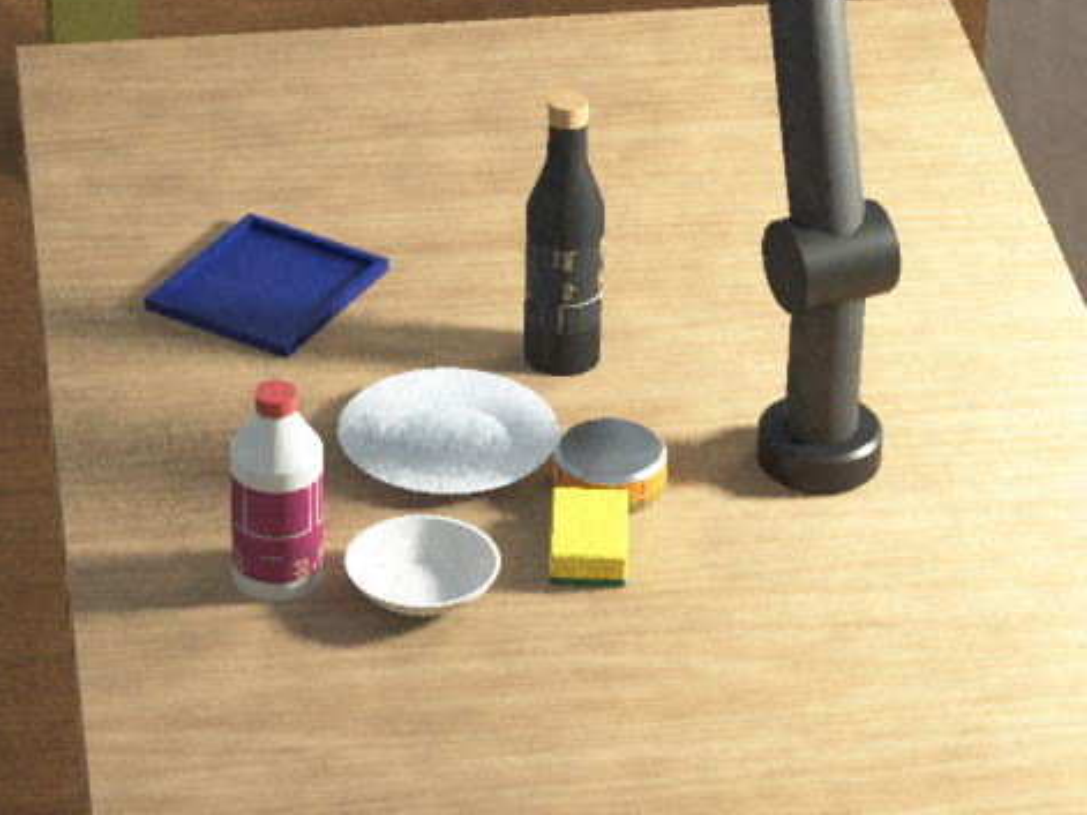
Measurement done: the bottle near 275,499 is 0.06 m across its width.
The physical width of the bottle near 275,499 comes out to 0.06 m.
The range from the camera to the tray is 3.52 m.
